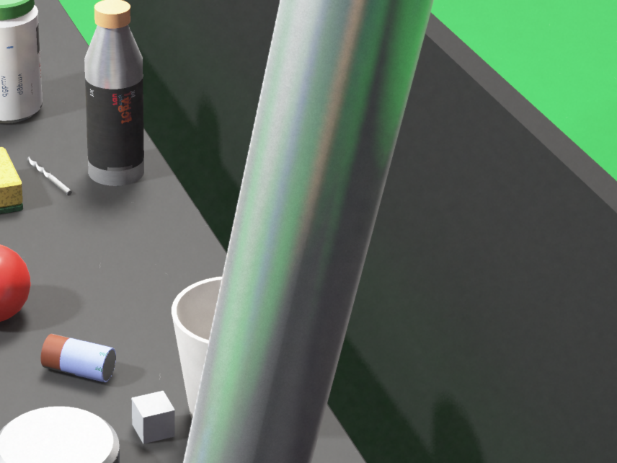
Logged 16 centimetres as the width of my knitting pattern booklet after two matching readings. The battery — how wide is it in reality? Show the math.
Depth ≈ 122.0 cm
Endpoints: (74, 374), (82, 341)
Size in the image = √((82 - 74)² + (374 - 341)²) = 34 px
Focal length ≈ 1660 px
Real size = depth × size in the image / focal length = 122.0 × 34 / 1660 = 2.5 cm
